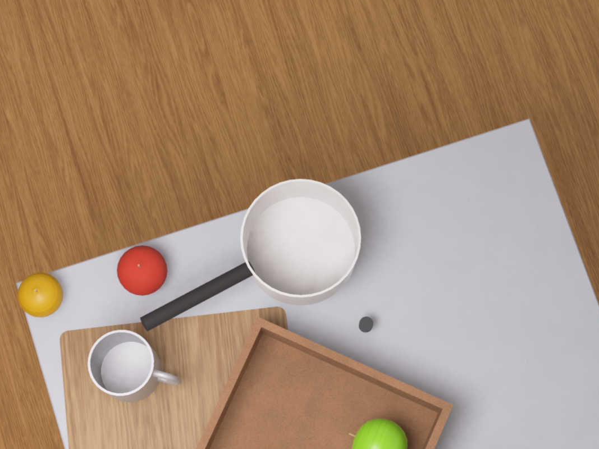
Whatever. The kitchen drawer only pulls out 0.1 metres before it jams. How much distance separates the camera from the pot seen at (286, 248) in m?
Around 2.1 metres.
